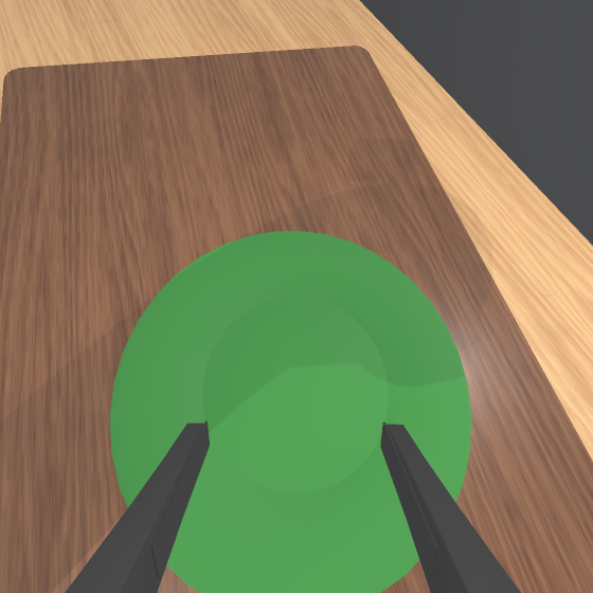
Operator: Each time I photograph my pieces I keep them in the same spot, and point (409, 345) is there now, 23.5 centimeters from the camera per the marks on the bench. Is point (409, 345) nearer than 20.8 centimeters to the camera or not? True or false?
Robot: False.
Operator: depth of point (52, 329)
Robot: 22.6 centimeters.
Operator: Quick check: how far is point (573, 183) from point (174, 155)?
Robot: 72.8 centimeters.
